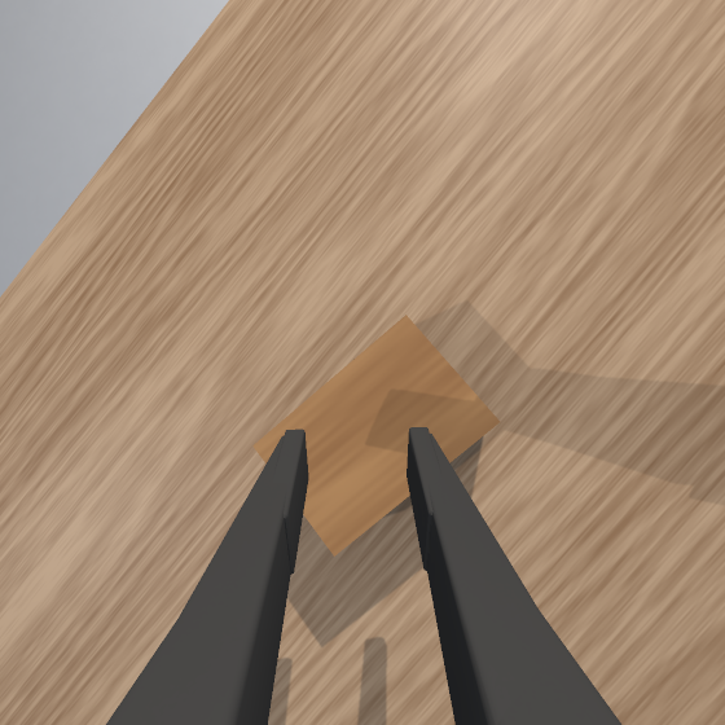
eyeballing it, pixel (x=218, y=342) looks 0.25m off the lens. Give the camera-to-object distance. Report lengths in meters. 0.193m.
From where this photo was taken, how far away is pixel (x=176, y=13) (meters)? 1.188m.
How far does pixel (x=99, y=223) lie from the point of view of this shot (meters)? 0.21m.
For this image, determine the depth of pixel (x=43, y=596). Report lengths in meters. 0.197m.
